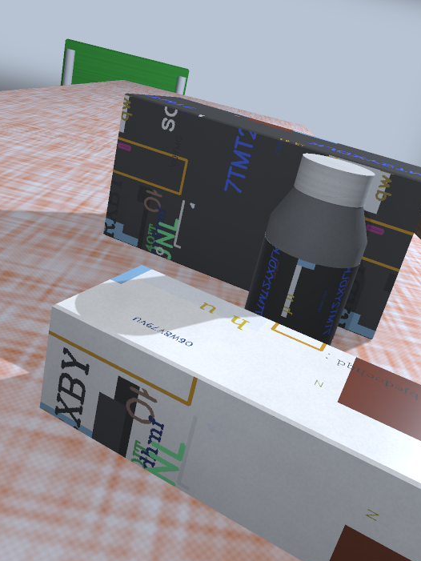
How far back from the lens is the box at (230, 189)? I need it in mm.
263 millimeters
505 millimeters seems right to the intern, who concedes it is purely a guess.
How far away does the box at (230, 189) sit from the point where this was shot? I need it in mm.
263 millimeters
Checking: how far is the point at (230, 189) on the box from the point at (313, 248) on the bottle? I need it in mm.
92 millimeters
